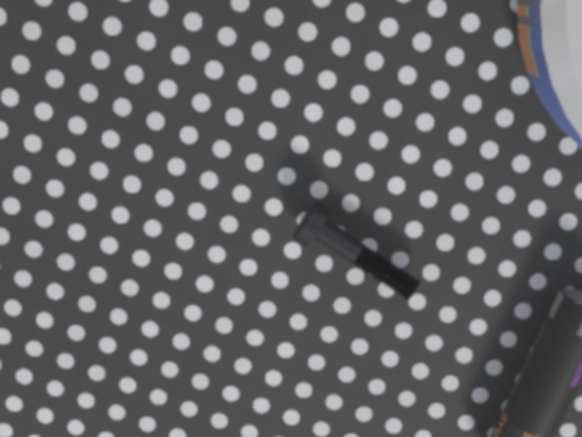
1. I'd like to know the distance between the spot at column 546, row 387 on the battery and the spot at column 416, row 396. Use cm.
about 3.5 centimeters
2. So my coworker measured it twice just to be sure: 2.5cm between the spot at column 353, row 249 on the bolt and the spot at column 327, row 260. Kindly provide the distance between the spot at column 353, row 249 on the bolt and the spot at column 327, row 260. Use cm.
2.5 centimeters
